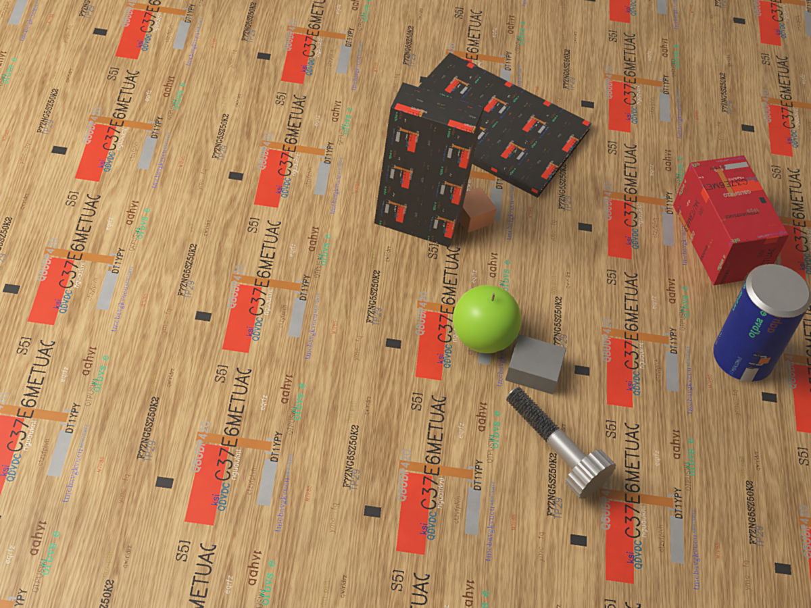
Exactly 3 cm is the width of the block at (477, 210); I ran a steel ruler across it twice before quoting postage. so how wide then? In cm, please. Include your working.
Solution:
Actual size ≈ 3.0 cm (from the question)
So the width is 3.0 cm.
